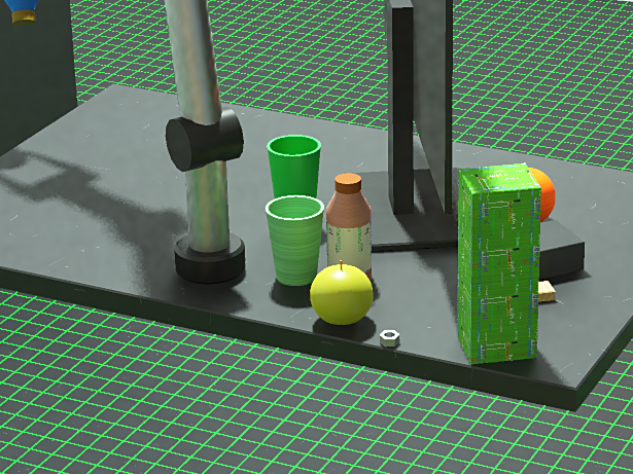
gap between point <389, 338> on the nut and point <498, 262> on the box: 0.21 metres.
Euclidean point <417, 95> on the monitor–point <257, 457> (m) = 1.33
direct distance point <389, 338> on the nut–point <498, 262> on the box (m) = 0.21
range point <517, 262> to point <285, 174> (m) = 0.54
